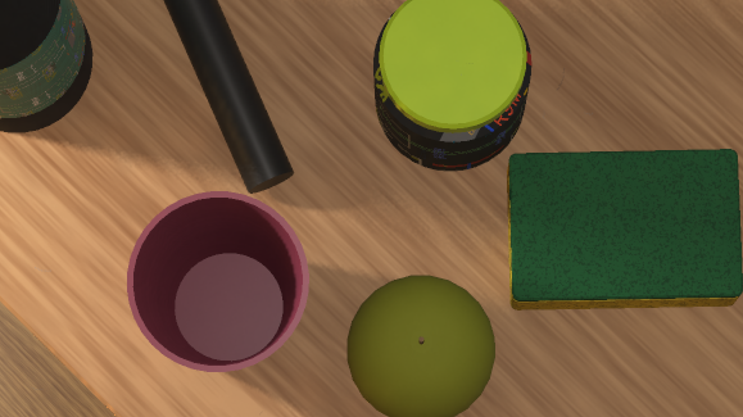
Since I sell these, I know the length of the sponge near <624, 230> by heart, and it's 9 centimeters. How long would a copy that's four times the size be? 36 centimeters
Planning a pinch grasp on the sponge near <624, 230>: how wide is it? 6 centimeters
